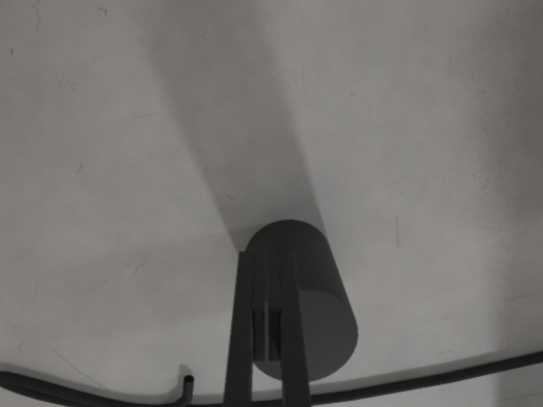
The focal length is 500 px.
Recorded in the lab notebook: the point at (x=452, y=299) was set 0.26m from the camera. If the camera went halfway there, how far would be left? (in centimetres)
13 cm
